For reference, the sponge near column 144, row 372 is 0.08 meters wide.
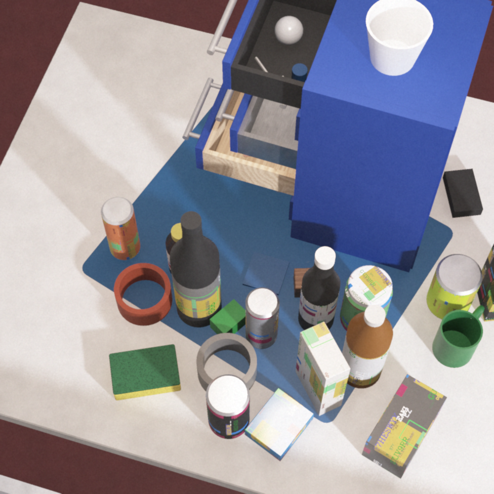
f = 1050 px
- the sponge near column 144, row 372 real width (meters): 0.08
